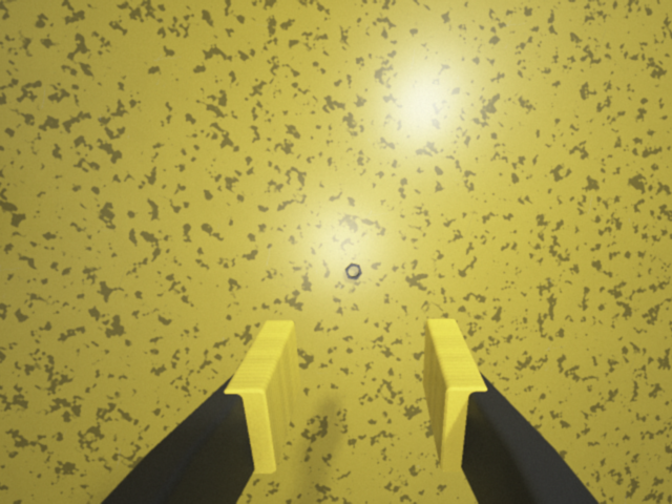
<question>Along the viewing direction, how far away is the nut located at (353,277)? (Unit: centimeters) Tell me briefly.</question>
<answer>20.4 centimetres or so.</answer>
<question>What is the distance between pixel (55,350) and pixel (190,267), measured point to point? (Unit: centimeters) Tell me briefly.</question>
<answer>Around 9.1 centimetres, point to point.</answer>
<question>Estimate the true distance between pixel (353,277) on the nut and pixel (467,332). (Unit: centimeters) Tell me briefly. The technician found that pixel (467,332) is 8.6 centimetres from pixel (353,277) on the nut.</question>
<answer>Straight line: 8.6 centimetres.</answer>
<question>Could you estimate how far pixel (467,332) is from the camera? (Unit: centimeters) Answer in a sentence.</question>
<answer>That's 20.9 centimetres.</answer>
